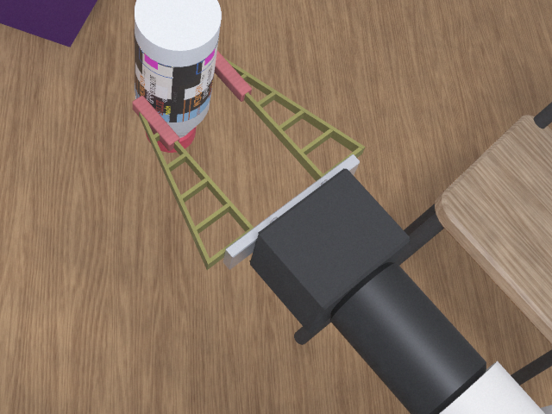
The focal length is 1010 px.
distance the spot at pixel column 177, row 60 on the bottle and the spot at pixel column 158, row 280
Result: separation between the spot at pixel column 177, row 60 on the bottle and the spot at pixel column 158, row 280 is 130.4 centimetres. 130.4 centimetres
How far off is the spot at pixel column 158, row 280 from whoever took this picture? Around 176.1 centimetres
